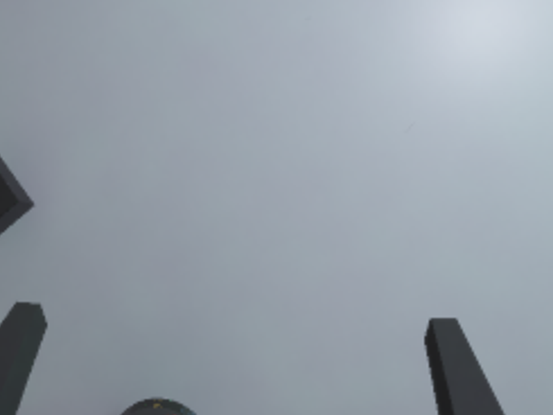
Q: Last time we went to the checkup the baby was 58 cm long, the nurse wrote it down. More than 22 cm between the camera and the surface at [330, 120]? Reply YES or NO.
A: YES
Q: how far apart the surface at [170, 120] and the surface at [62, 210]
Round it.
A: 8 cm
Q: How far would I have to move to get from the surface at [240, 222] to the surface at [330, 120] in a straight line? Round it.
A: 8 cm
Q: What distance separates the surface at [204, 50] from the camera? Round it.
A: 32 cm
